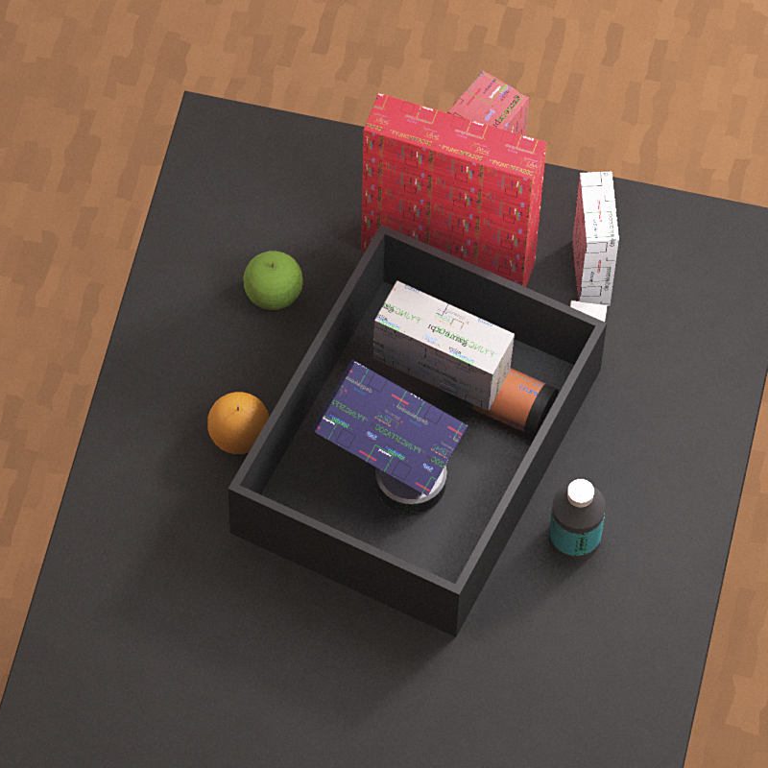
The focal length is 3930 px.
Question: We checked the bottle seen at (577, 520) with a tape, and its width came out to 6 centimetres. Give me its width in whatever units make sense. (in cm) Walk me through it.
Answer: Actual size ≈ 6.0 cm (from the question)
There's nothing to calculate: the width is 6.0 cm.
